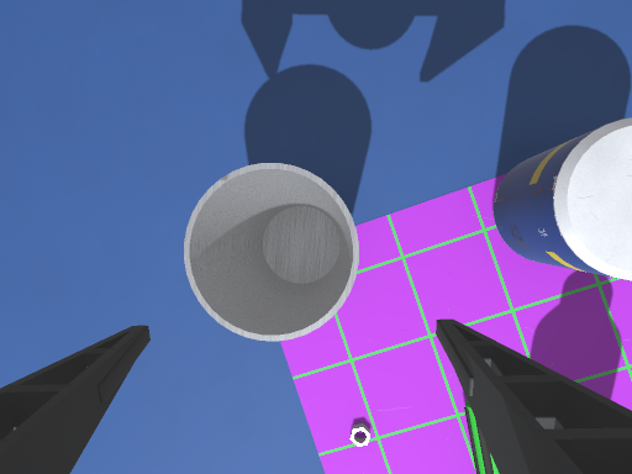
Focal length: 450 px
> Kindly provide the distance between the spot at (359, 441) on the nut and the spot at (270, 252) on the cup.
approx. 0.15 m
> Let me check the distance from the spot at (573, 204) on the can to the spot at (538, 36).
approx. 0.17 m
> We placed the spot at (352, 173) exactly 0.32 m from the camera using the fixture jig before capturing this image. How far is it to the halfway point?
0.16 m
